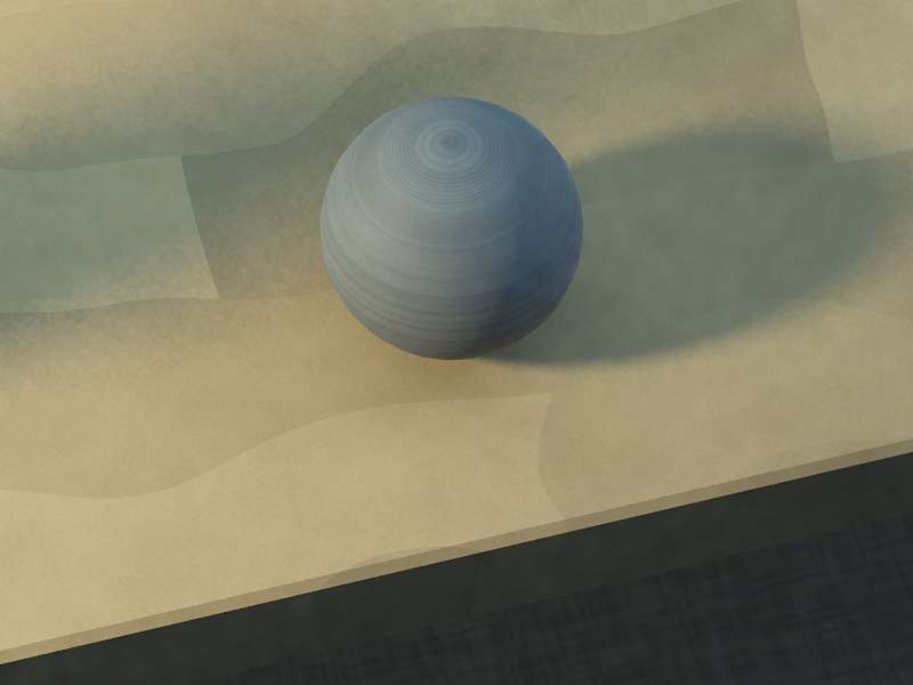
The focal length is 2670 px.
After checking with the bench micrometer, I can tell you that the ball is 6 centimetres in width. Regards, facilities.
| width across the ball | 6 centimetres |
